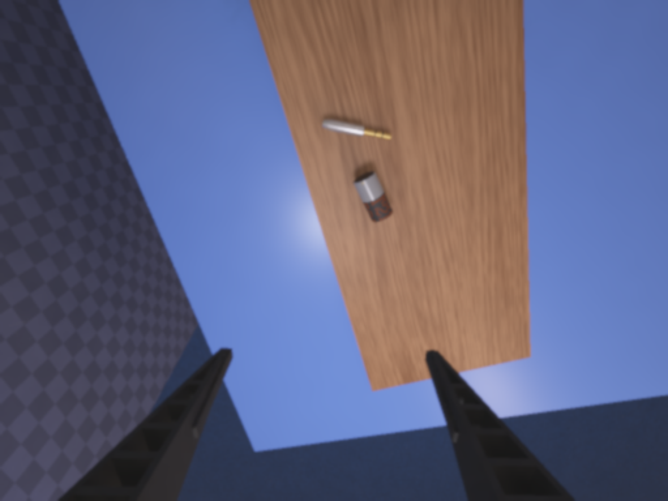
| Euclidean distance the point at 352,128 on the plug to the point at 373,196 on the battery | 7 centimetres |
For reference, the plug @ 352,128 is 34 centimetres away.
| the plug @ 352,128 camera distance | 34 centimetres |
